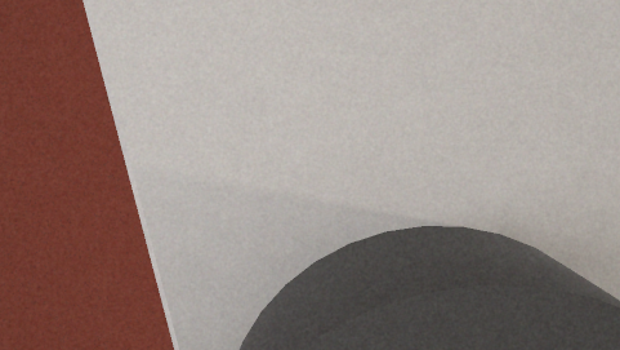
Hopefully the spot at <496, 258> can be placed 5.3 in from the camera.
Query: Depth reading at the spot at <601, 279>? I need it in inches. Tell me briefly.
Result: 5.8 in, roughly.
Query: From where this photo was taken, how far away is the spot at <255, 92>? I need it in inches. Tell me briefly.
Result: Roughly 5.6 in.
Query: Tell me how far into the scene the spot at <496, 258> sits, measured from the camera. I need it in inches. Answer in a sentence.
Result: I'd estimate 4.6 in.
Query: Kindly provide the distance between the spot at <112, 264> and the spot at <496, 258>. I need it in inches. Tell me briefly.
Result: Around 39.7 in, point to point.
